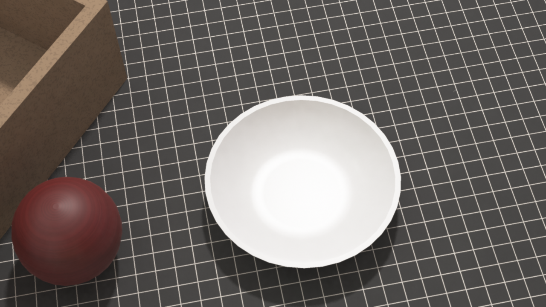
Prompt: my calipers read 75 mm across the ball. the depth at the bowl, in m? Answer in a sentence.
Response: The camera is 0.709 meters from the bowl.

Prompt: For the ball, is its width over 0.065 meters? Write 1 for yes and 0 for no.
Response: 1

